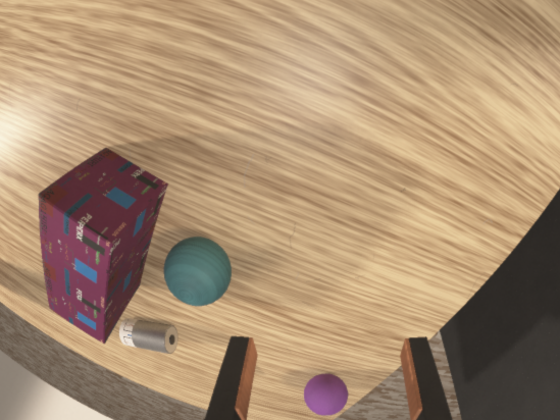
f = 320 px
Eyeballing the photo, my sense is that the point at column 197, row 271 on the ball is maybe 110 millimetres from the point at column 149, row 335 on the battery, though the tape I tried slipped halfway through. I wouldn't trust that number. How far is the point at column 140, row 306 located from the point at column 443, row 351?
1735 millimetres.
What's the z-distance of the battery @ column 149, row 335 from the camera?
243 millimetres.
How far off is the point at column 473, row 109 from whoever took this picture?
134 millimetres.
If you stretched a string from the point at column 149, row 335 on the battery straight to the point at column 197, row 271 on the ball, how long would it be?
124 millimetres.
